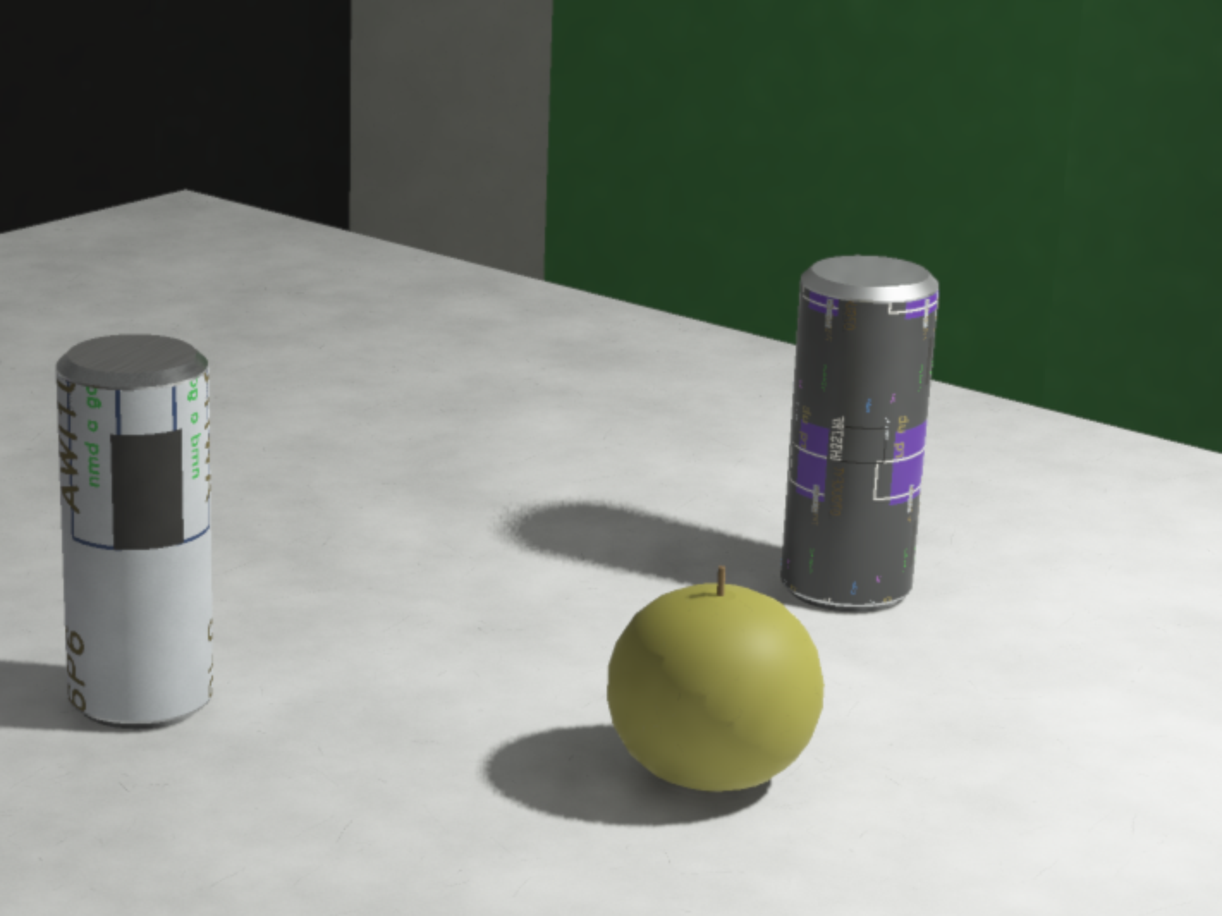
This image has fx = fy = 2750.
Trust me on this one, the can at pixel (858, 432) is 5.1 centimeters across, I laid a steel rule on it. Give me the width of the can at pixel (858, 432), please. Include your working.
Actual size ≈ 5.1 cm (your figure)
No estimate is needed, so the answer is 5.1 cm.
